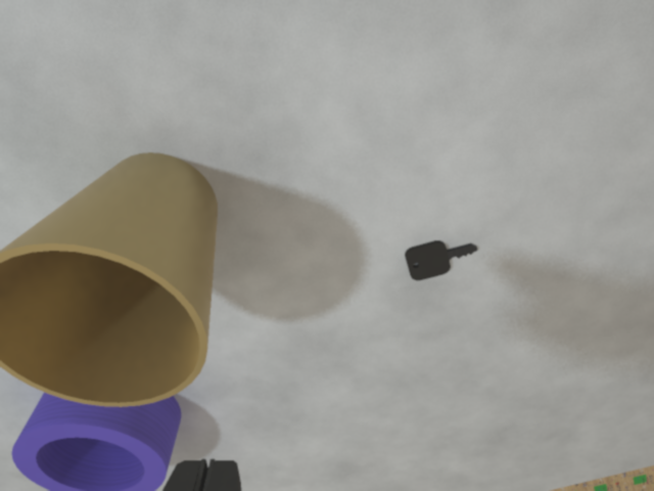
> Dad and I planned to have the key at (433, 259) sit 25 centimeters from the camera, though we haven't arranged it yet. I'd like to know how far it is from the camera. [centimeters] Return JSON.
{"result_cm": 28.4}
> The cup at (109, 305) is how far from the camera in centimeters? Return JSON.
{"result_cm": 23.4}
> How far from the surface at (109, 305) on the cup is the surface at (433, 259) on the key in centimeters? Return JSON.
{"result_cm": 18.8}
